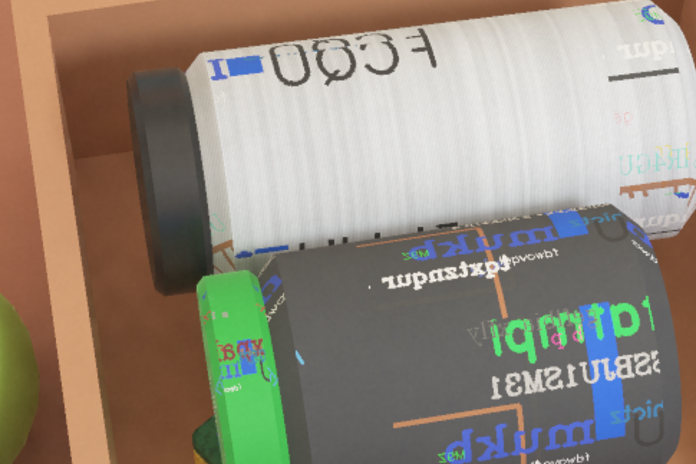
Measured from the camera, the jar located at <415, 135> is 63.7cm away.
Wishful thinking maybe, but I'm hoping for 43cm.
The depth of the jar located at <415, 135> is 63.7cm.
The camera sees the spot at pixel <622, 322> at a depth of 60cm.
